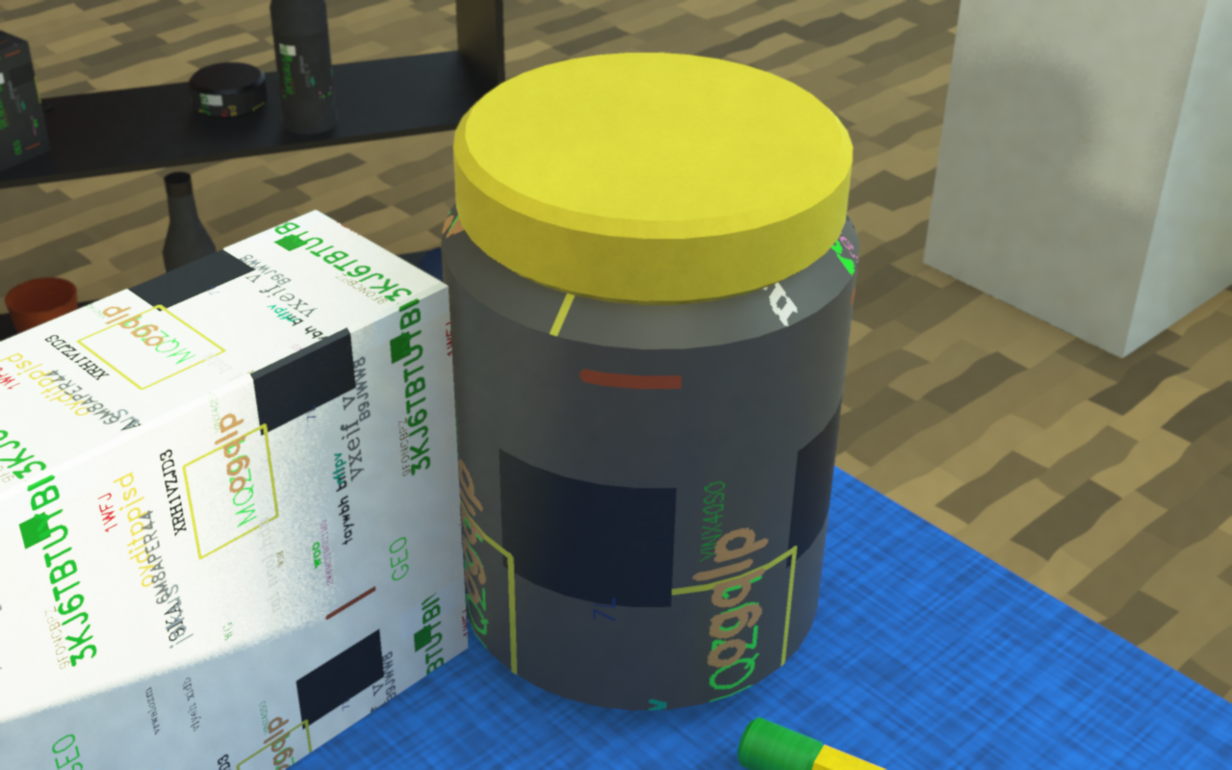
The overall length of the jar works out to 11.9 cm.
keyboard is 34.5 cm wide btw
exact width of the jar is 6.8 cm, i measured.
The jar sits 25 cm from the camera.
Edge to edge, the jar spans 6.8 cm.
